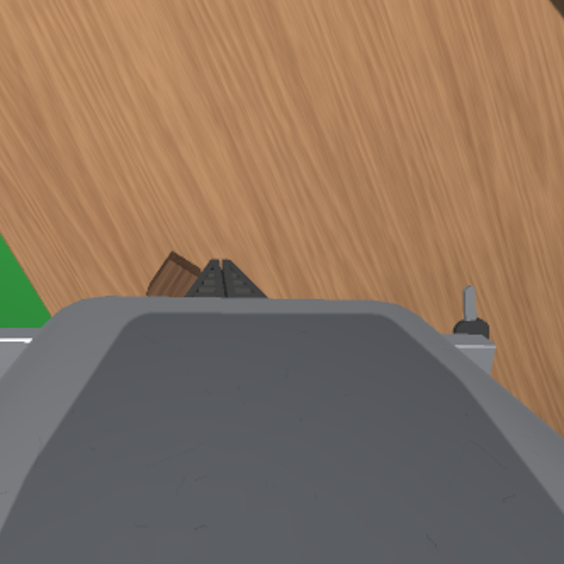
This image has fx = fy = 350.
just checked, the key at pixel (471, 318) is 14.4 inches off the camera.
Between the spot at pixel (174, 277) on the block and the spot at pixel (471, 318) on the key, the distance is 10.5 inches.
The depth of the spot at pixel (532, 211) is 13.4 inches.
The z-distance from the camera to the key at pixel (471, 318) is 14.4 inches.
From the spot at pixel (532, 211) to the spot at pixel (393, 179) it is 4.9 inches.
